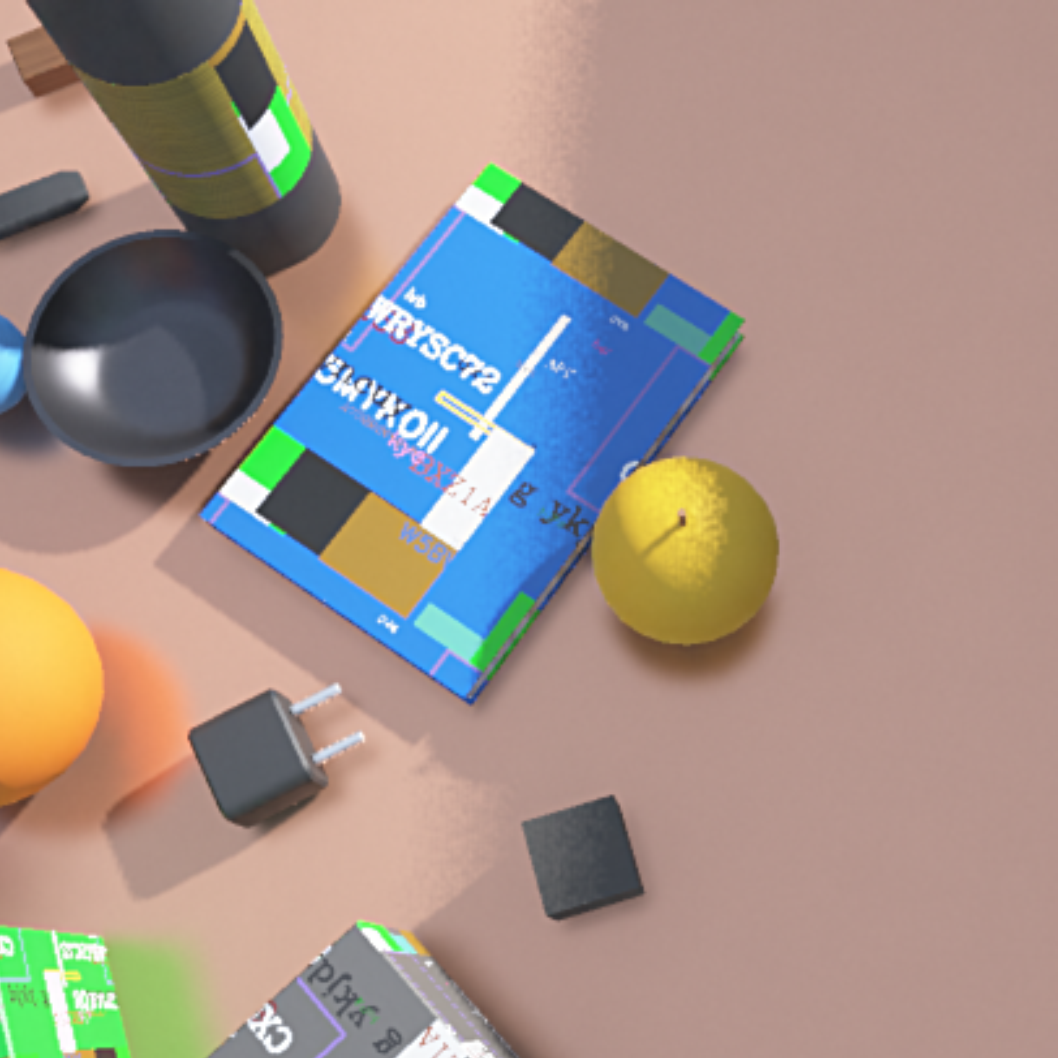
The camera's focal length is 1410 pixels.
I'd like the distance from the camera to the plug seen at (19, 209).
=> I'd say 53.9 cm.
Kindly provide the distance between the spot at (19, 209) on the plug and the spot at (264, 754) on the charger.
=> The distance is about 24.4 cm.
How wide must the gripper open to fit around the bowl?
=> Close to 9 cm.
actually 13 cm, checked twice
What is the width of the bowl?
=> 13 cm wide.
